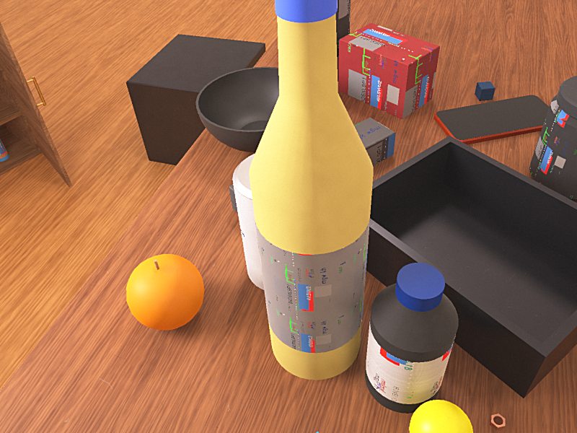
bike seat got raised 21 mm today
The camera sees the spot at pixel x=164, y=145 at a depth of 2123 mm.
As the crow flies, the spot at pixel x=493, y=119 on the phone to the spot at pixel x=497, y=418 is 398 mm.
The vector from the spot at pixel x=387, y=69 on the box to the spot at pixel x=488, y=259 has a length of 284 mm.
